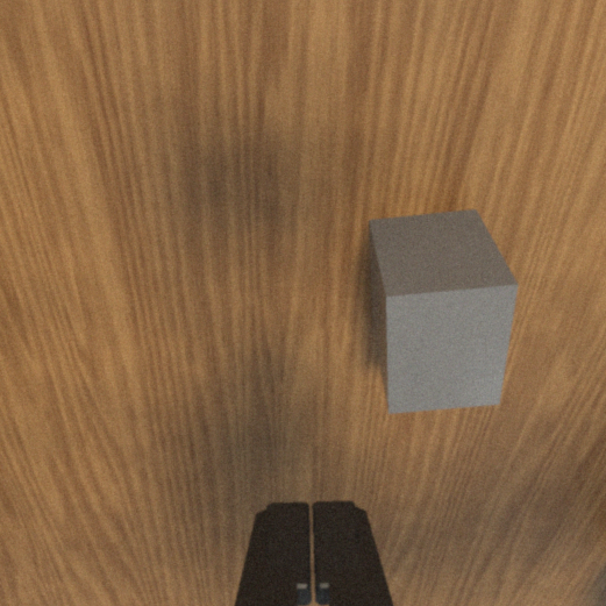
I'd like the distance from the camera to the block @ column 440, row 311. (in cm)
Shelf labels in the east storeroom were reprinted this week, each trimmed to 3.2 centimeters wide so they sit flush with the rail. About 17.2 centimeters.
